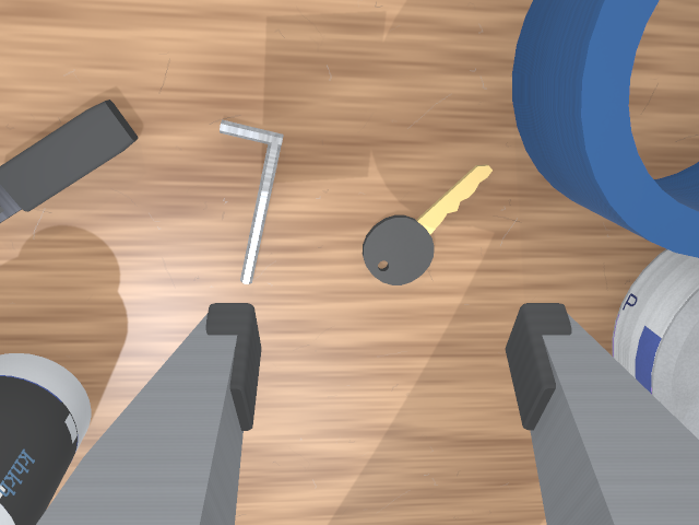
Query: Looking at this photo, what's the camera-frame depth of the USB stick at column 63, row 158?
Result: ~17.7 centimeters.
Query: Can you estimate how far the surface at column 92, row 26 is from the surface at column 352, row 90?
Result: ~8 centimeters.
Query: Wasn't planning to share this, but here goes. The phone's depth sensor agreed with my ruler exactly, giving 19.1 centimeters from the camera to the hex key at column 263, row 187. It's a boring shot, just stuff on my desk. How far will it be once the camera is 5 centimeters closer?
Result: 14.1 centimeters.
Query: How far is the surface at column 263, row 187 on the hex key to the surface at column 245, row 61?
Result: ~3.9 centimeters.
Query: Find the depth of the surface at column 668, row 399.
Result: ~20 centimeters.
